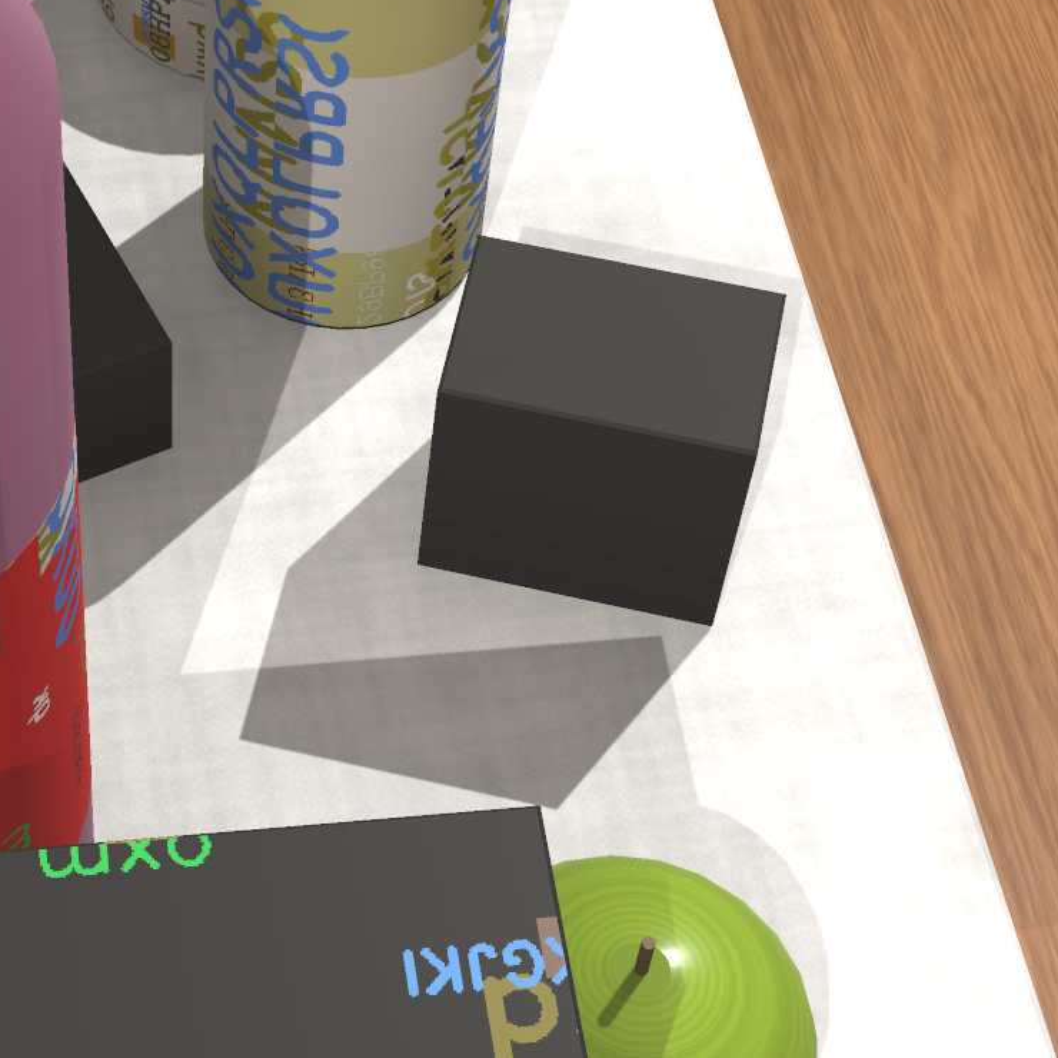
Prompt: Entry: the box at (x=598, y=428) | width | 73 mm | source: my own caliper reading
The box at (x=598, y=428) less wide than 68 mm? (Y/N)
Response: N

